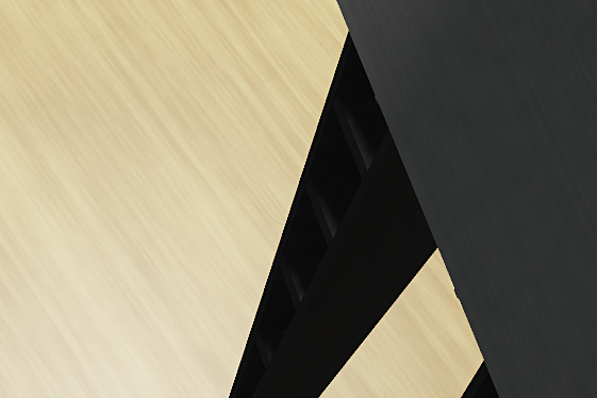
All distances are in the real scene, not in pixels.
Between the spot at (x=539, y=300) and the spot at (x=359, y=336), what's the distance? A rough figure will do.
4 in
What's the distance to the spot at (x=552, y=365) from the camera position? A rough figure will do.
11 in
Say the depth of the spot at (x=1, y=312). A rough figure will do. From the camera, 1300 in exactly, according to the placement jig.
About 30 in, going by the photo. Is 1300 in a typo?
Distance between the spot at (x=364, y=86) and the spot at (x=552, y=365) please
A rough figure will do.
3 in
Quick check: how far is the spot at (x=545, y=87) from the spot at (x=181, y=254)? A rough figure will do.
20 in
